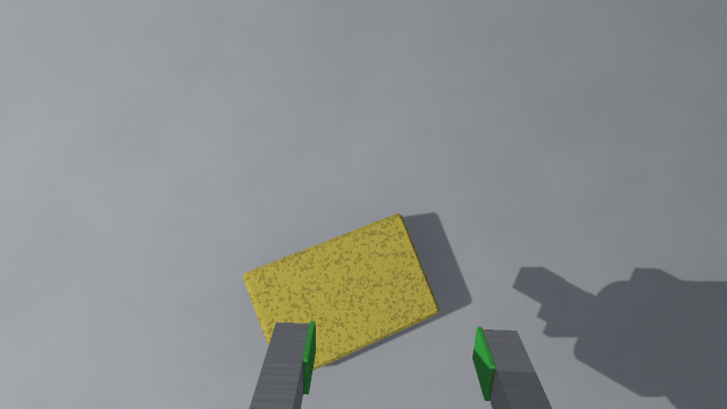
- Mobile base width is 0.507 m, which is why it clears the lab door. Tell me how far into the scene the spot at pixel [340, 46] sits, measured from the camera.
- 0.304 m.
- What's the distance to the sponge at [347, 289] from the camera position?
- 0.252 m.
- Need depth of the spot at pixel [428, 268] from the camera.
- 0.295 m.
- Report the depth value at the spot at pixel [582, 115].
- 0.332 m.
